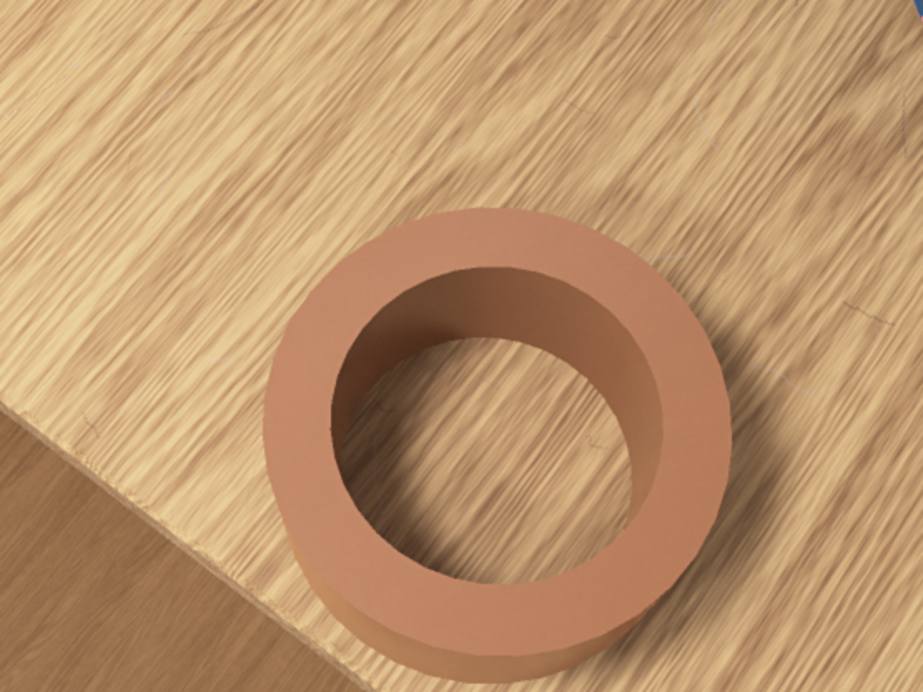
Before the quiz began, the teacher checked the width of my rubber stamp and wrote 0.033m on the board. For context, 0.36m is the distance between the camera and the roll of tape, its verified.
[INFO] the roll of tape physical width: 0.11m
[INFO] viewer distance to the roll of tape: 0.36m
